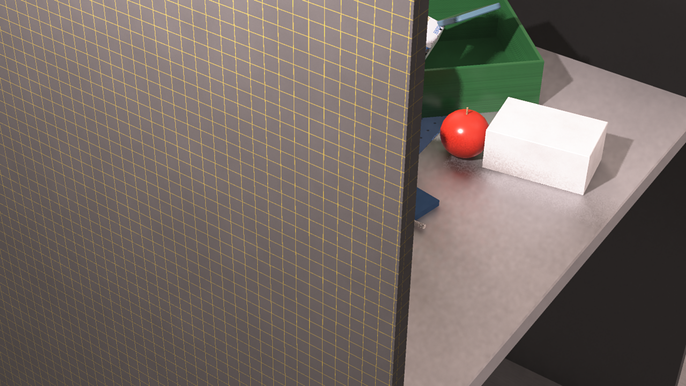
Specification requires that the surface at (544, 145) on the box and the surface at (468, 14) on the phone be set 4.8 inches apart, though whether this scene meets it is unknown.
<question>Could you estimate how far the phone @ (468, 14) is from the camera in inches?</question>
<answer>62.2 inches.</answer>
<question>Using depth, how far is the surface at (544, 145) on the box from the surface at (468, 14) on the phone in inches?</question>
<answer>8.9 inches.</answer>
